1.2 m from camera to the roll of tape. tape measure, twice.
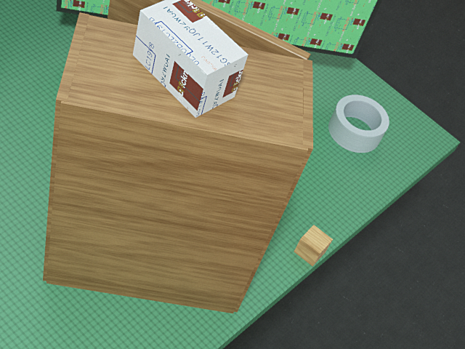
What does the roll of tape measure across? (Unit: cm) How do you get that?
Distance ~ 120.0 cm (given)
Endpoints: (333, 111), (382, 135)
Size in the image = sqrt((382 - 333)**2 + (135 - 111)**2) = 55 px
Focal length ~ 810 px
Physical size = distance * size in the image / focal length = 120.0 * 55 / 810 = 8.1 cm
